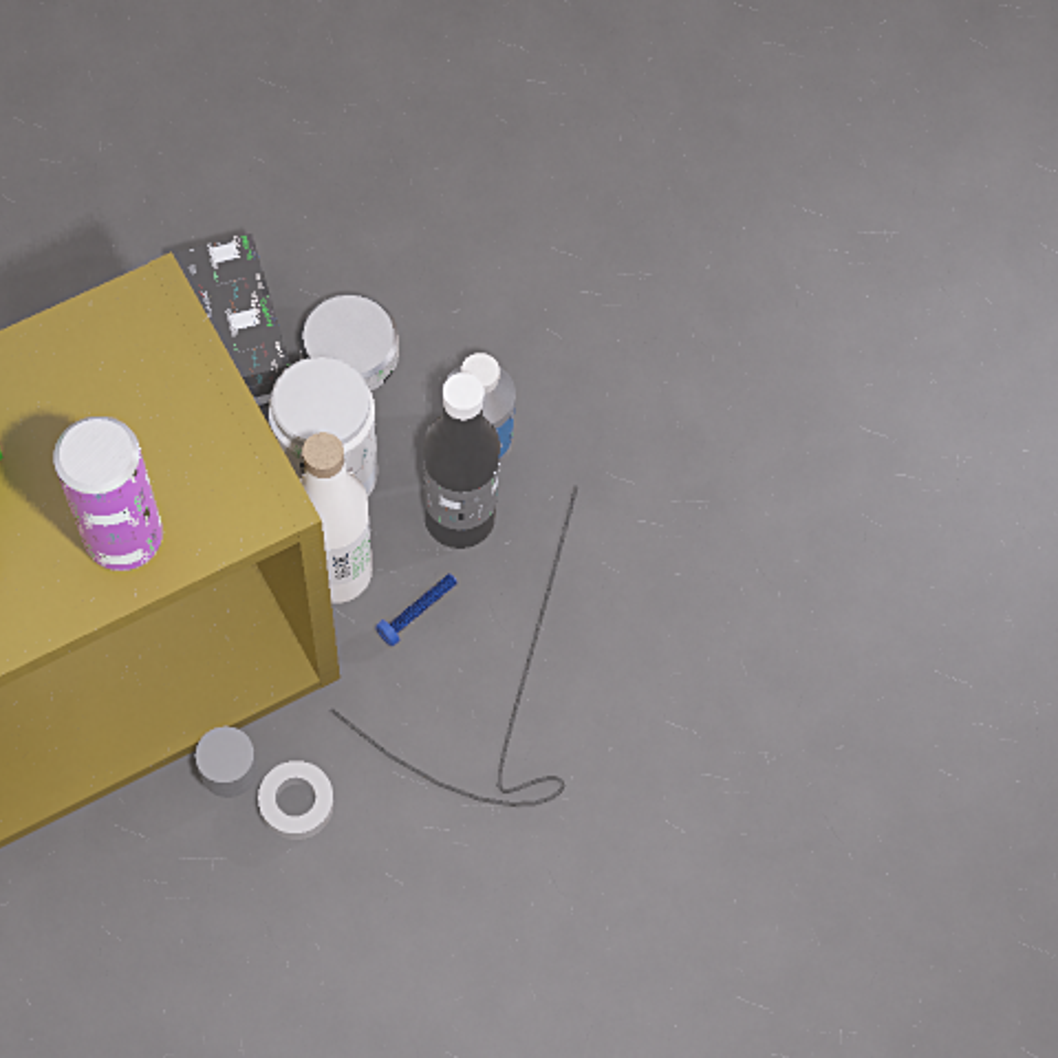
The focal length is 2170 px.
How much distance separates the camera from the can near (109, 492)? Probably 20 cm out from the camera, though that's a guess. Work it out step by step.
Actual span ~ 5.1 cm
Opposite edges: (71, 506), (148, 480)
Span in the image = sqrt((148 - 71)**2 + (506 - 480)**2) = 81 px
Depth = focal length * actual span / span in the image = 2170 * 5.1 / 81 = 136.6 cm
